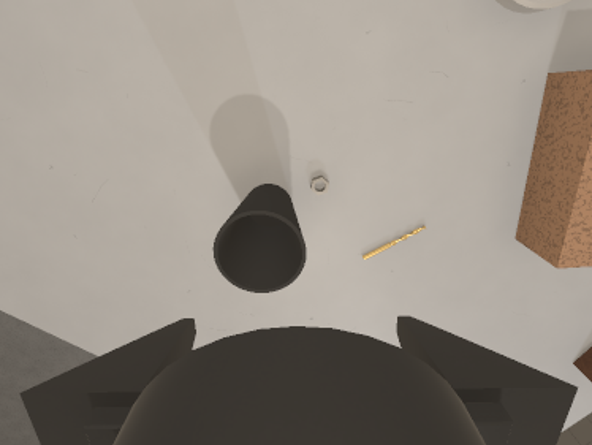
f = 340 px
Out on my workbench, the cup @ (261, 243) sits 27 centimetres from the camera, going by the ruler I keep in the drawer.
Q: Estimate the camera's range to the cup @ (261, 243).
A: The distance between the lens and the cup @ (261, 243) is 27 centimetres.
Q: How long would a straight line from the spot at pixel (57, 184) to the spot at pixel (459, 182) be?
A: The spot at pixel (57, 184) and the spot at pixel (459, 182) are 33.9 centimetres apart.
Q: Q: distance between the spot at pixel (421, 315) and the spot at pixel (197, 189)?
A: The Euclidean distance from the spot at pixel (421, 315) to the spot at pixel (197, 189) measures 24.8 centimetres.
